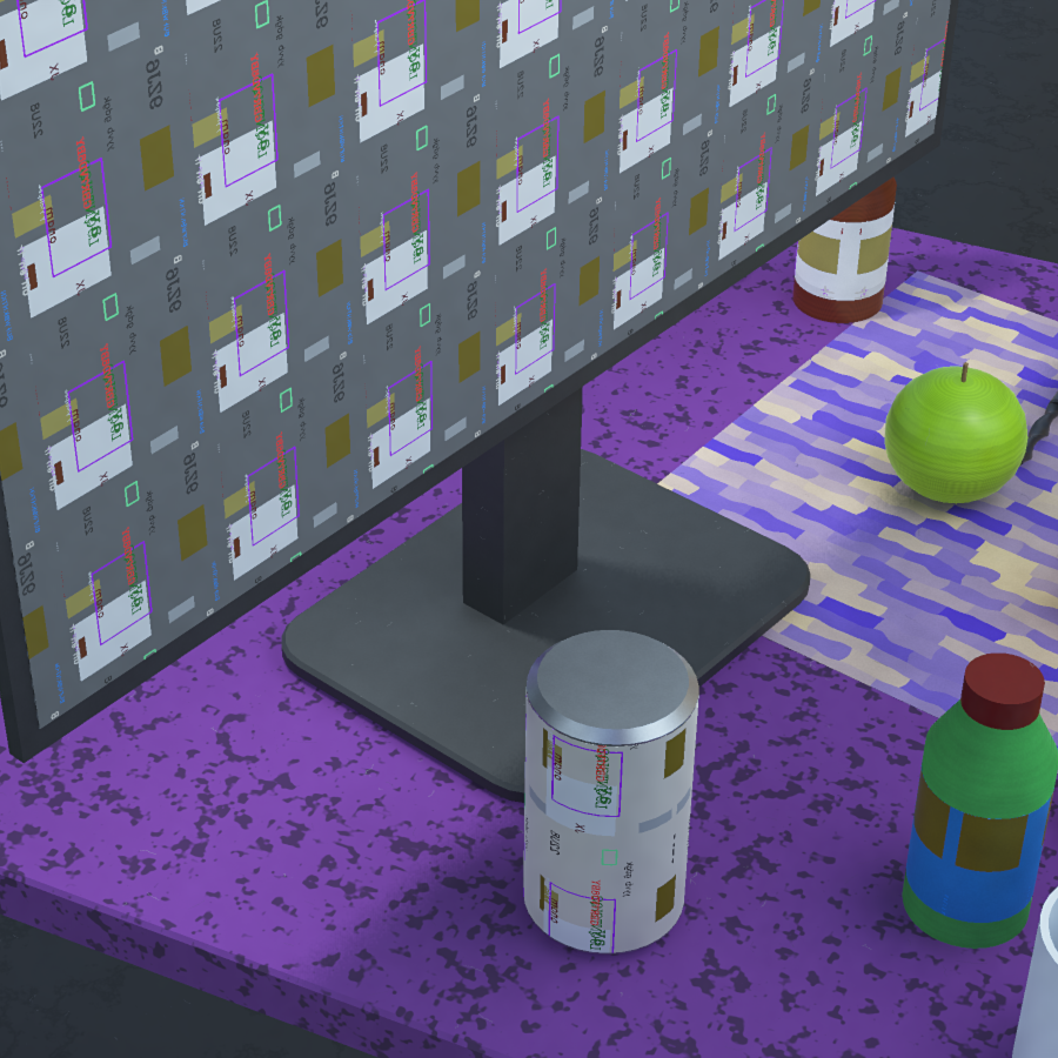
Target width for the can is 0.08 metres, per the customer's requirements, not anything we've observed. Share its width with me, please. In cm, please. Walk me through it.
Depth ≈ 92.2 cm
Endpoints: (524, 791), (691, 793)
Size in the image = √((691 − 524)² + (793 − 791)²) = 167 px
Focal length ≈ 2370 px
Physical size = depth × size in the image ÷ focal length = 92.2 × 167 ÷ 2370 = 6.5 cm
